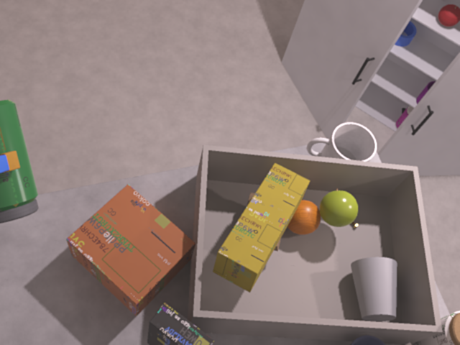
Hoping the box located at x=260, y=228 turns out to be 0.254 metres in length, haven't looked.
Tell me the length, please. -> 0.217 metres
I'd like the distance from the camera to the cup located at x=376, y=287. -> 0.924 metres
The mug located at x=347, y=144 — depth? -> 1.115 metres
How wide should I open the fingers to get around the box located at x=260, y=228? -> 0.071 metres
